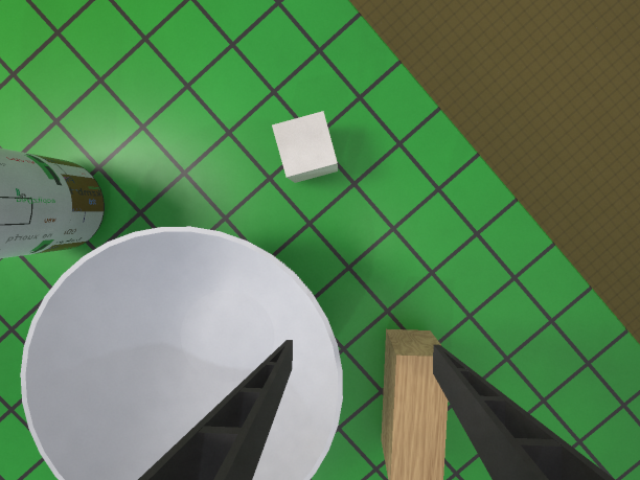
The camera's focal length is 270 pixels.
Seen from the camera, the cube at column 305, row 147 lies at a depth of 186 millimeters.
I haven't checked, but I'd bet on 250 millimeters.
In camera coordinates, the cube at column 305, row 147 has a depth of 186 millimeters.
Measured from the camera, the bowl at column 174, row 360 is 244 millimeters away.
